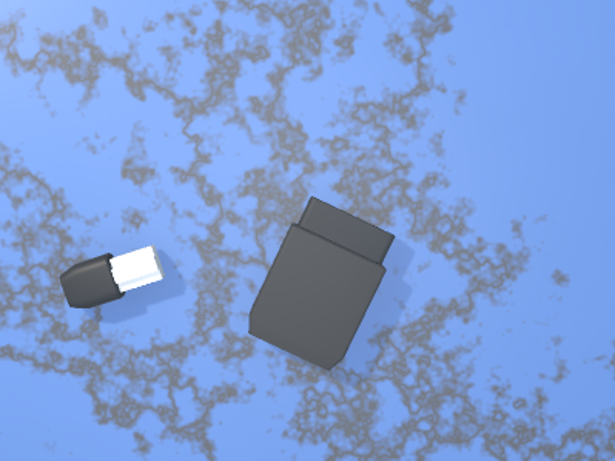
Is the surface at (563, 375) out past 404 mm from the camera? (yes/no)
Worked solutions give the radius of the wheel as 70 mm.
No.
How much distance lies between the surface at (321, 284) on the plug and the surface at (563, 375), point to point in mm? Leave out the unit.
93
